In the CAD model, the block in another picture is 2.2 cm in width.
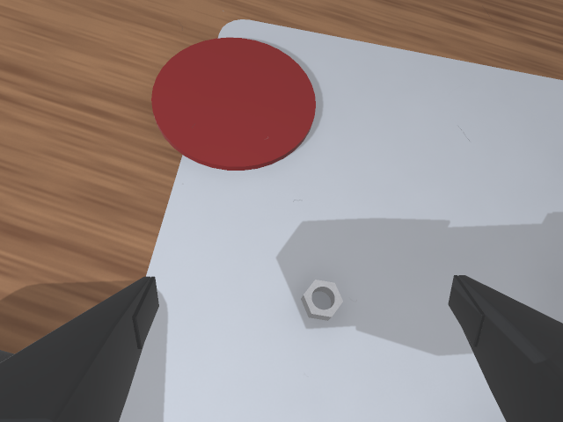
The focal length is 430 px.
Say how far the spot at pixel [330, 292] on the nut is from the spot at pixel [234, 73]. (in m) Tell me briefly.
Roughly 0.14 meters.
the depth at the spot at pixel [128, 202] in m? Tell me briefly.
That's 0.214 meters.
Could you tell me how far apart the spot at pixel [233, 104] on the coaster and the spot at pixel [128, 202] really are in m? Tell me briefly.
Just about 0.08 meters.
